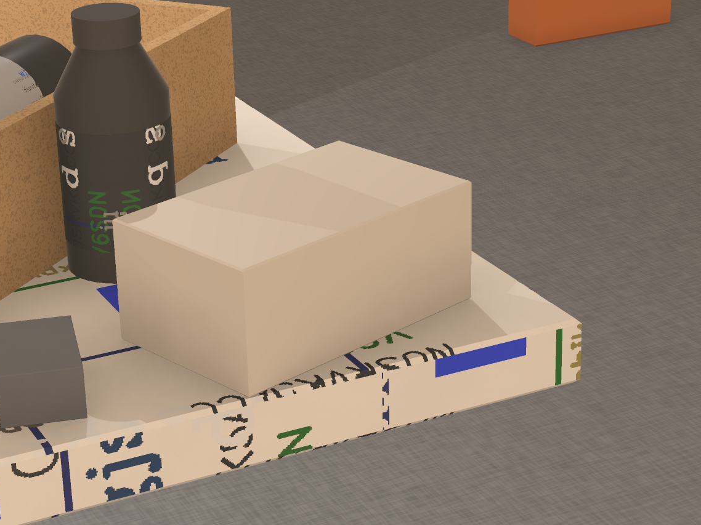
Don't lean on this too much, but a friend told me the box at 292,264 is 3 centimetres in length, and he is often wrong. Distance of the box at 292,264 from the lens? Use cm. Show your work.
Physical size ≈ 15.6 cm
Endpoints: (121, 329), (471, 207)
Apparent size = sqrt((471 - 121)^2 + (329 - 207)^2) = 371 px
Focal length ≈ 1880 px
Distance from the camera = focal length * physical size / apparent size = 1880 * 15.6 / 371 = 79.1 cm
